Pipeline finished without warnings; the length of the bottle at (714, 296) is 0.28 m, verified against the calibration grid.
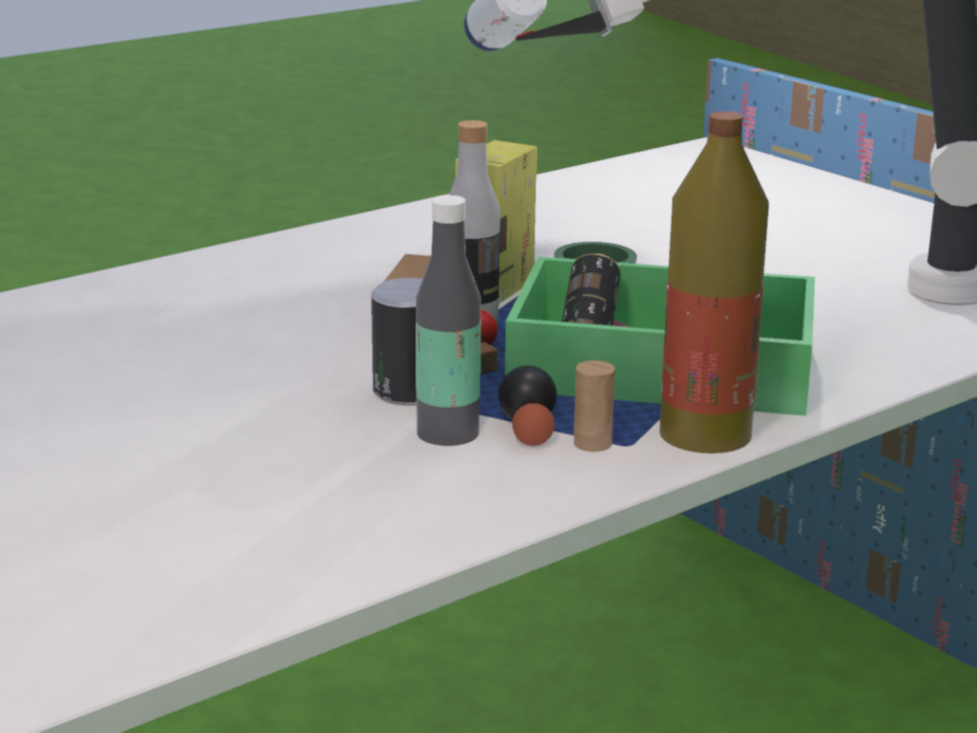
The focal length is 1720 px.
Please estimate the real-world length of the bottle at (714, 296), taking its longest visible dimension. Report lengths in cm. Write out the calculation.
Real size = 28.0 cm (as stated)
There's nothing to calculate: the length is 28.0 cm.
